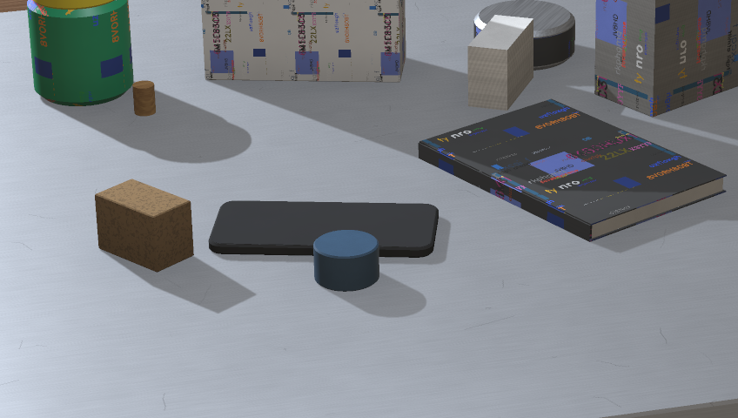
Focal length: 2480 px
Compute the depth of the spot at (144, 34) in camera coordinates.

The depth is 2.16 m.

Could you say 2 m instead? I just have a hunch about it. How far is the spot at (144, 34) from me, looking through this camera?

I'd estimate 2.16 m.

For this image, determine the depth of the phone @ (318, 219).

Looks like 1.78 m.

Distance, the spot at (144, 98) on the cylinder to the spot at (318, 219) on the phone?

Approximately 0.27 m.

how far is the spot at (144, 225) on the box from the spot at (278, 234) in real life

Just about 0.1 m.

